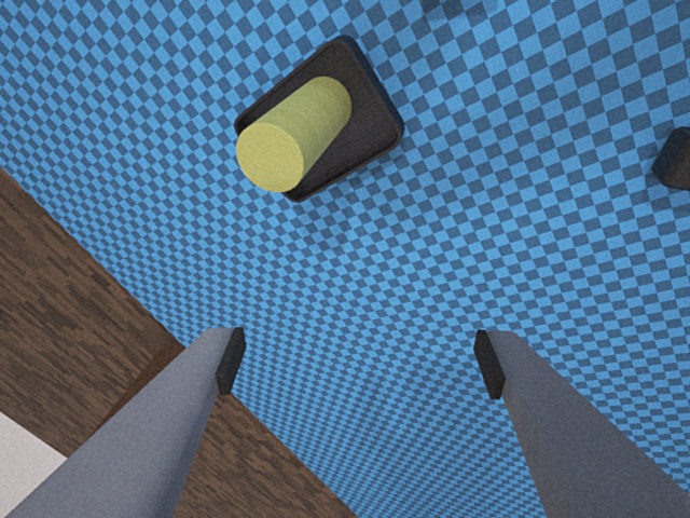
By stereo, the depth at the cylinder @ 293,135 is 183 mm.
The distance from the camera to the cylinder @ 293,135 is 183 mm.
